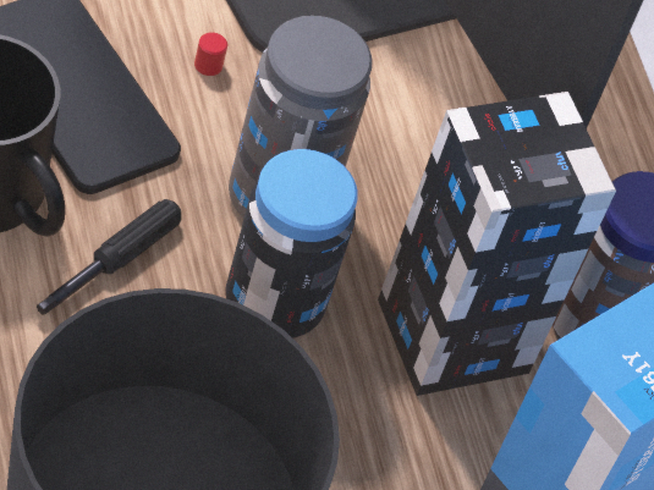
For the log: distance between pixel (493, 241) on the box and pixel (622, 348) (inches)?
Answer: Roughly 5 inches.
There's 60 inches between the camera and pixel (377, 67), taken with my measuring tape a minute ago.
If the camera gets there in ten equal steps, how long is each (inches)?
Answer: 6 inches.
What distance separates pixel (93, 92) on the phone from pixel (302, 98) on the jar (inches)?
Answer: Roughly 7.4 inches.
